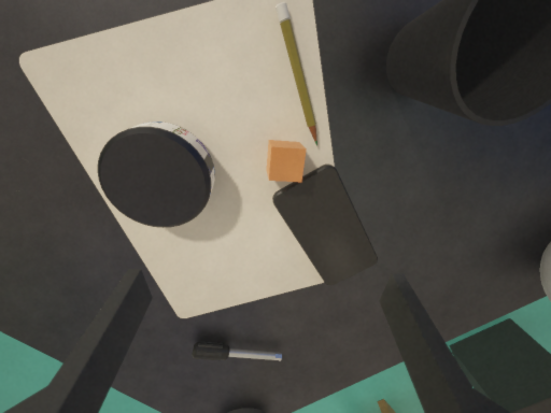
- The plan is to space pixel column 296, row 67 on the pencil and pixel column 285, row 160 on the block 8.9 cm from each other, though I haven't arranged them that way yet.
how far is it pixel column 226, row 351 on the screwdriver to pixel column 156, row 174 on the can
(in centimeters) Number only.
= 25.5
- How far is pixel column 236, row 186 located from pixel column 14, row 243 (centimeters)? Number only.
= 22.4
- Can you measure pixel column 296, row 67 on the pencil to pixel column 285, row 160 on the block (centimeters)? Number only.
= 7.2
